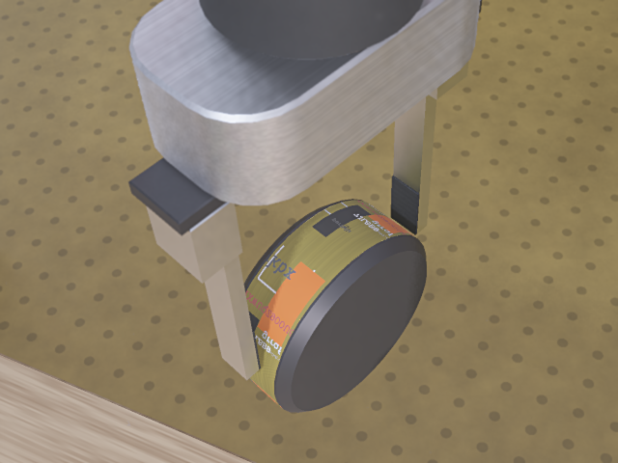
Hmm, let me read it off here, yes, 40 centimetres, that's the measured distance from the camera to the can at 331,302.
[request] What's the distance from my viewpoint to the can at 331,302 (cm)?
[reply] It's 40 centimetres.
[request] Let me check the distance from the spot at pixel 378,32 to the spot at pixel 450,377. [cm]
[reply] I get 138 centimetres.
